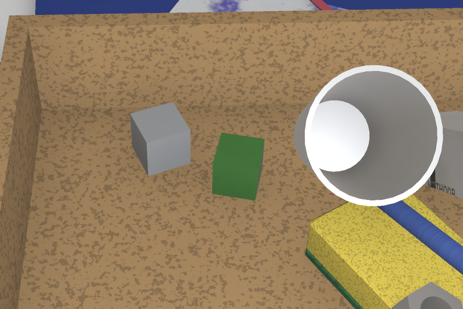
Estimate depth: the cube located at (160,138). Around 54.6 cm.
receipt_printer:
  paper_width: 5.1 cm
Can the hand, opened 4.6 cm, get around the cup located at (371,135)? No.
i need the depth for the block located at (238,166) Around 53.3 cm.
